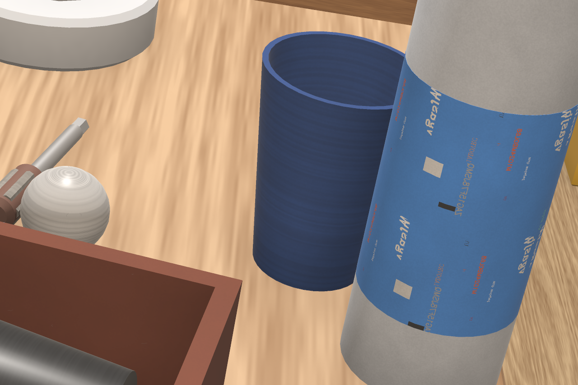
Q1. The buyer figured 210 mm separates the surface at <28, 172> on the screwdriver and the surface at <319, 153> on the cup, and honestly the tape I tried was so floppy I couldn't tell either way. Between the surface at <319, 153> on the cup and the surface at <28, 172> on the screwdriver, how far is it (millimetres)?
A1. Roughly 158 mm.

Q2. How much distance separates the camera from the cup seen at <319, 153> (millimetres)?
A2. Roughly 667 mm.

